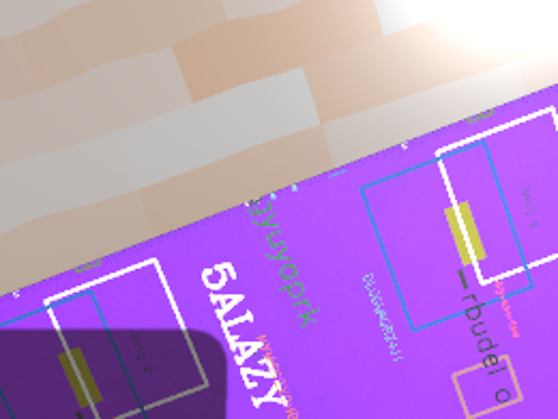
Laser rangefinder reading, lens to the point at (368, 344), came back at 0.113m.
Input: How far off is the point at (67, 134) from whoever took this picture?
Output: 0.125m
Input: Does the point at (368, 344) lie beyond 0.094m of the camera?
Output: Yes
